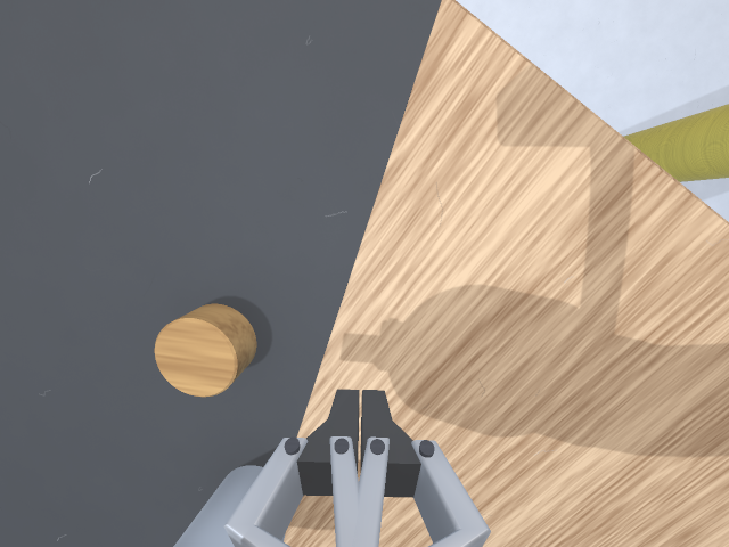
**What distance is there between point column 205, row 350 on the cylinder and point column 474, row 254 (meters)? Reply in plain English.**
Straight line: 0.14m.

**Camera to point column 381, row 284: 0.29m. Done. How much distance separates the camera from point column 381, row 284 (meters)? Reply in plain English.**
You said it's 0.29m.

